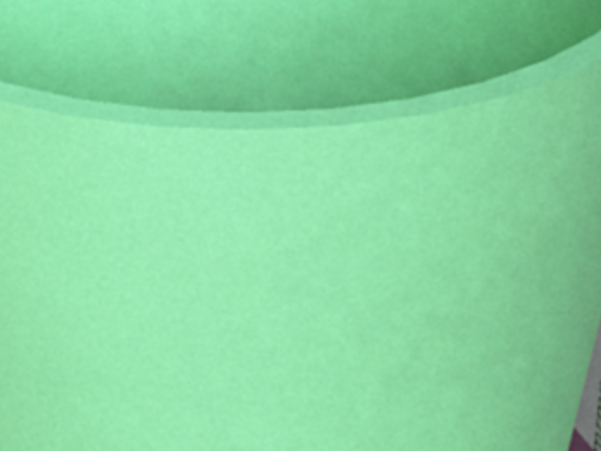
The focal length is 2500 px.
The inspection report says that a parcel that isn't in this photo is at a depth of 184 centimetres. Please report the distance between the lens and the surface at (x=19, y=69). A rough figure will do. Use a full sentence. In camera coordinates, the surface at (x=19, y=69) has a depth of 28 centimetres.
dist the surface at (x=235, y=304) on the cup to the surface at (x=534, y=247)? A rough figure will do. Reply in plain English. Straight-line distance, the surface at (x=235, y=304) on the cup to the surface at (x=534, y=247): 3 centimetres.
